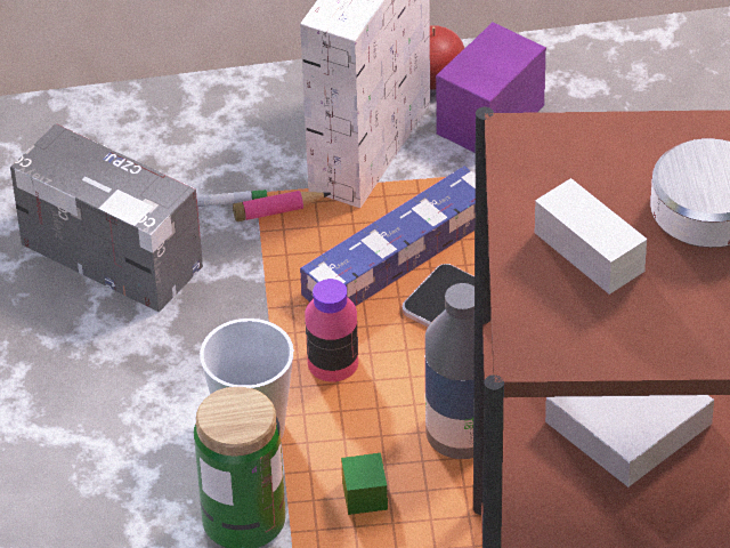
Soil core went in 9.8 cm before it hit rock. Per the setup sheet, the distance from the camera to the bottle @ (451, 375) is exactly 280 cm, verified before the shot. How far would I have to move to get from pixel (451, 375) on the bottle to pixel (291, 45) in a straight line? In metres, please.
0.79 metres.
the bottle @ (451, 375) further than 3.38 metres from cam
Nope.
